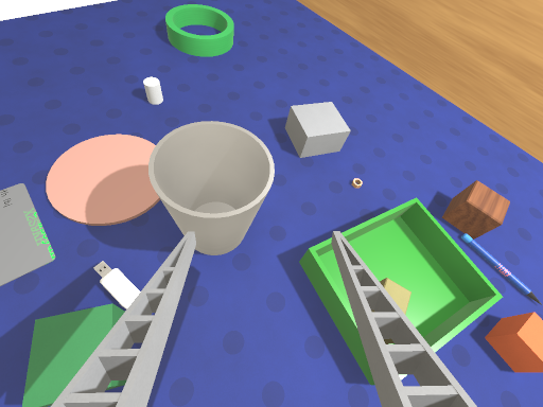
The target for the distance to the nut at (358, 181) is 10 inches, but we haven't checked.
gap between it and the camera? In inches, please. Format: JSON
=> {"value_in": 11.9}
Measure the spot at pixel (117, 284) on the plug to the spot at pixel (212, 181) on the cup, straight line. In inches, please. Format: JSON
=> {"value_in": 4.2}
